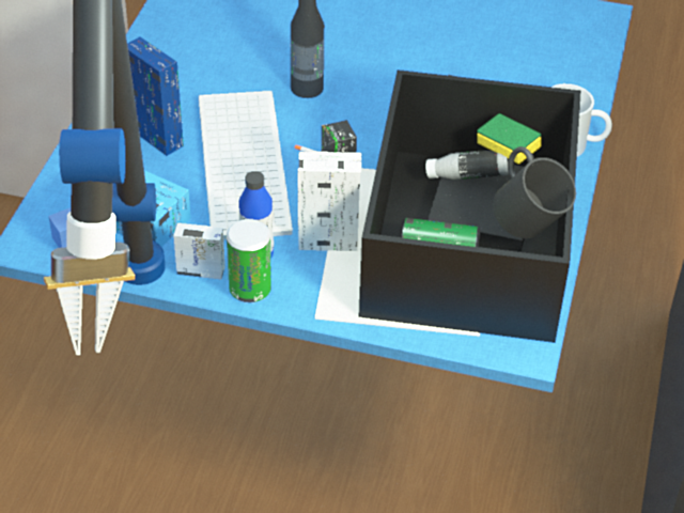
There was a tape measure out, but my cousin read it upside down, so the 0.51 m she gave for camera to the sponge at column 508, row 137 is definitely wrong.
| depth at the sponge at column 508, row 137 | 2.32 m |
